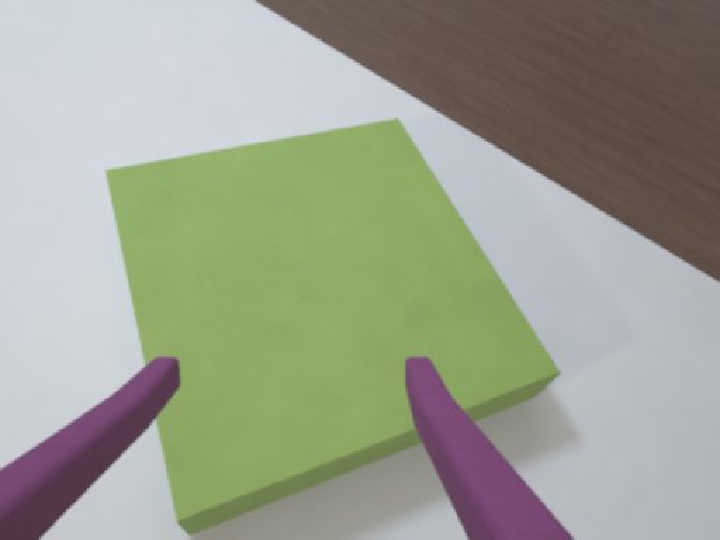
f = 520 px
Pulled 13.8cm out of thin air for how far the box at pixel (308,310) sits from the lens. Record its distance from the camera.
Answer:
28cm
